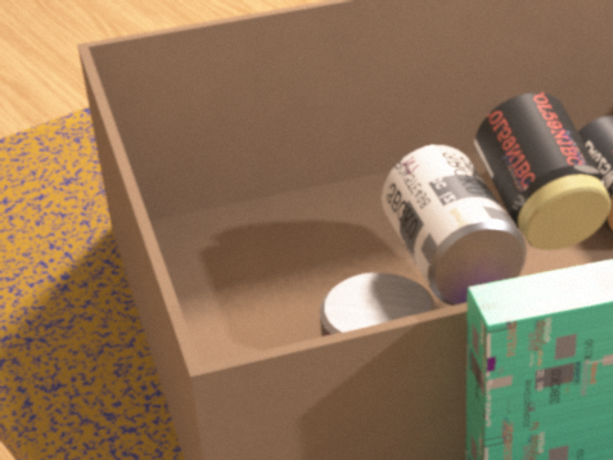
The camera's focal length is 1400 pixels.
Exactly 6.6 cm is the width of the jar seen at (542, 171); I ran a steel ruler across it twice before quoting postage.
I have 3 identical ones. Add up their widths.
19.8 cm

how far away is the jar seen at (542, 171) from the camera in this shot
92.2 cm

